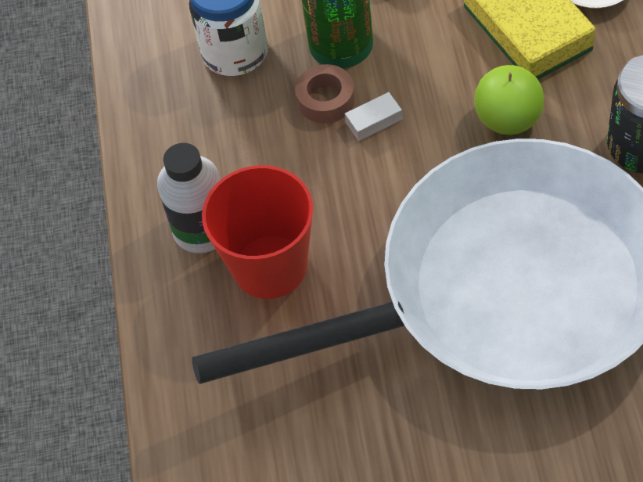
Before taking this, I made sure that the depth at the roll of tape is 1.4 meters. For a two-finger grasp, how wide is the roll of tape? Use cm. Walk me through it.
Depth = 140.0 cm (as stated)
Opposite edges: (296, 98), (353, 89)
Apparent span = sqrt((353 - 296)^2 + (98 - 89)^2) = 58 px
Focal length: about 1480 px
Real span = depth * apparent span / focal length = 140.0 * 58 / 1480 = 5.5 cm
